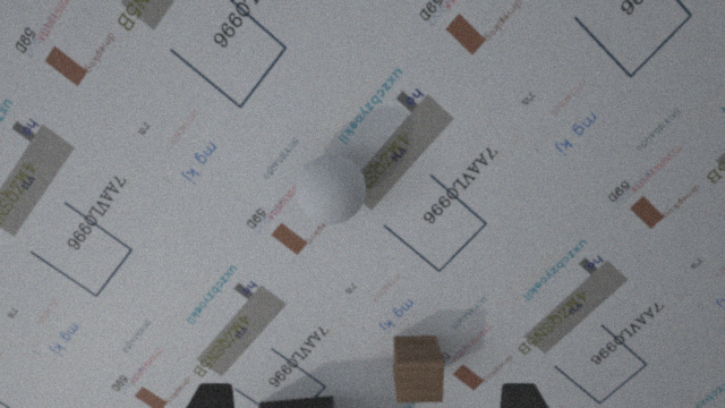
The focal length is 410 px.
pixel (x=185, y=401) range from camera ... 11.8 inches.
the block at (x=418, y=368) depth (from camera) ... 10.2 inches.
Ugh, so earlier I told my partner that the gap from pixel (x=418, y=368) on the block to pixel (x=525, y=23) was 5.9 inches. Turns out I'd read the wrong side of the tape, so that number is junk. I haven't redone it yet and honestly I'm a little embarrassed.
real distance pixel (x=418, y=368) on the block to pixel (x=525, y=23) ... 8.4 inches.
